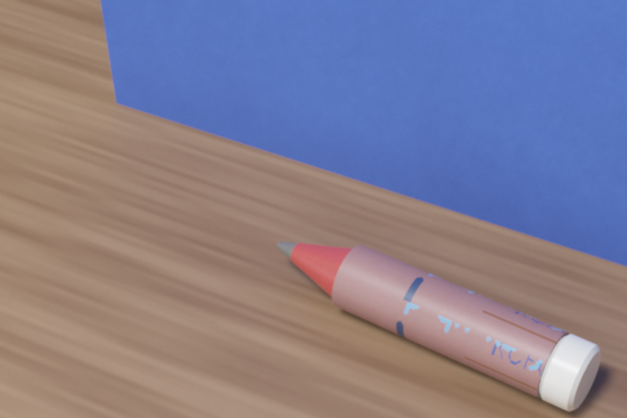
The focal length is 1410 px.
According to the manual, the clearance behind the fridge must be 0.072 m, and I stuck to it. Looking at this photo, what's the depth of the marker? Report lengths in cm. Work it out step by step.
True size ≈ 1.6 cm
Edge pixels: (421, 344), (448, 282)
Apparent size = √((448 − 421)² + (344 − 282)²) = 68 px
Depth = focal length × true size / apparent size = 1410 × 1.6 / 68 = 33.2 cm
